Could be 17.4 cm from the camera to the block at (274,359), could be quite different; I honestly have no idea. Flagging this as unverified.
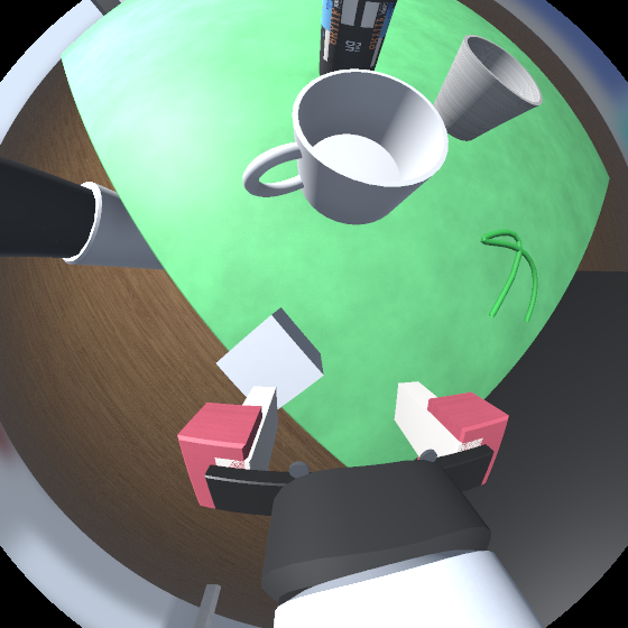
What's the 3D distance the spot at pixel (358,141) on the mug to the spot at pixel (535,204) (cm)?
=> ~21.9 cm
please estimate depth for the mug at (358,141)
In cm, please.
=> ~16.6 cm
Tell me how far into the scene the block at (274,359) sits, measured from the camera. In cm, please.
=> ~14.1 cm
